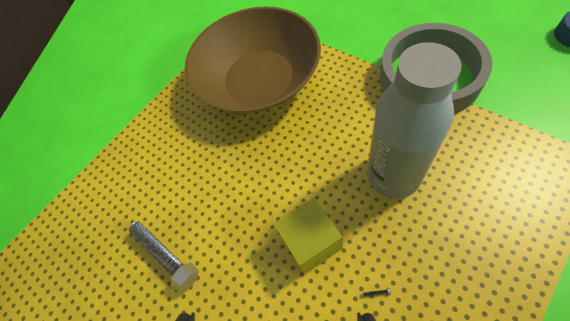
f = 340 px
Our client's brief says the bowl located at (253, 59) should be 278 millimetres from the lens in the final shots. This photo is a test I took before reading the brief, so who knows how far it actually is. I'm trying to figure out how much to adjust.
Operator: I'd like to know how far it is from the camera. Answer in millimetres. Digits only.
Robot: 363
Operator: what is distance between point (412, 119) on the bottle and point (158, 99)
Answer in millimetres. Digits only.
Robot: 275
